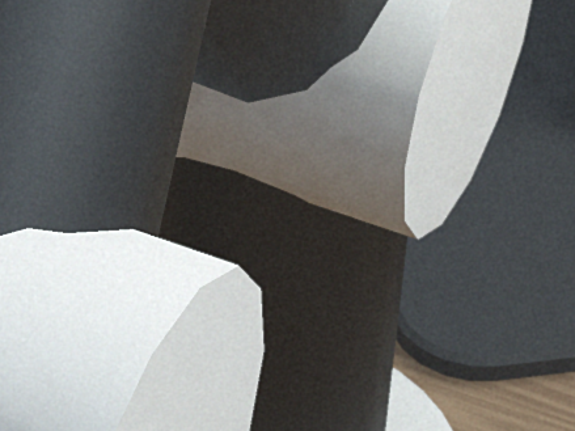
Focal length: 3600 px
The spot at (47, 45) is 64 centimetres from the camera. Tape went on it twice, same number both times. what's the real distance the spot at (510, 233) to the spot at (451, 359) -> Straight line: 5.8 centimetres.
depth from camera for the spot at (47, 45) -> The answer is 64 centimetres.
